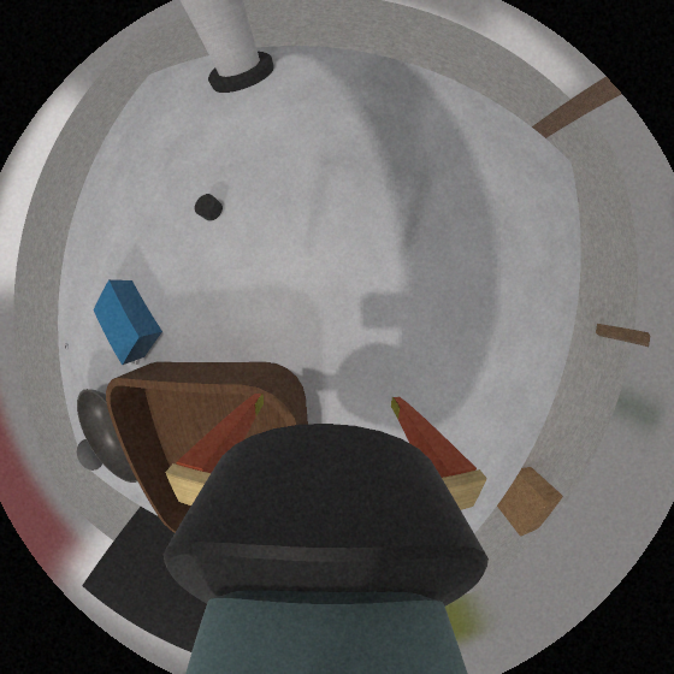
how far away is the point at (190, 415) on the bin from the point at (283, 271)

About 18.8 centimetres

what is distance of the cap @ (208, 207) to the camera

About 17 centimetres

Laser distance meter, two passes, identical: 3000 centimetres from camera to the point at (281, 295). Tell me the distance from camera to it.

About 20.4 centimetres, going by the photo. Is 3000 centimetres a typo?

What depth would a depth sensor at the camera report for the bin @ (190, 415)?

About 21.5 centimetres

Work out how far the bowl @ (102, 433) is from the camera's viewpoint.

About 20.5 centimetres

